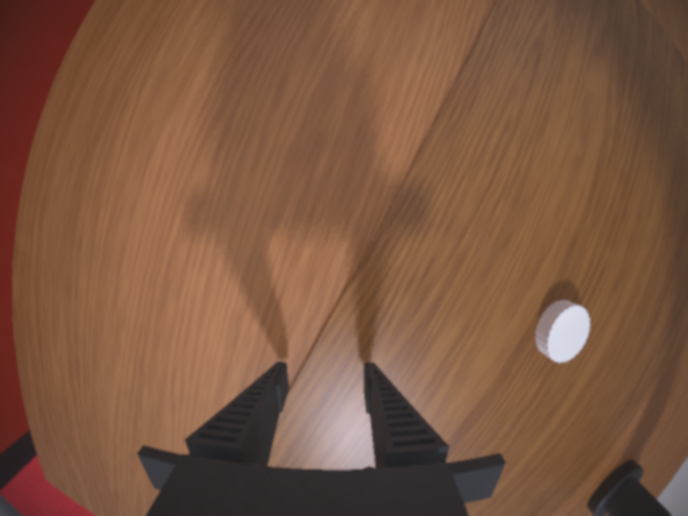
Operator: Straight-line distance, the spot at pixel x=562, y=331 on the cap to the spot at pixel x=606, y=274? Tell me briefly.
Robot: About 66 millimetres, straight-line.
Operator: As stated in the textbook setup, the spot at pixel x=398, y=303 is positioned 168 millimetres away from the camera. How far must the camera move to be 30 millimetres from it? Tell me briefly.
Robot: It works out to 138 millimetres.
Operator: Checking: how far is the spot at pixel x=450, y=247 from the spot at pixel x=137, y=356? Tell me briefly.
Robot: I get 212 millimetres.
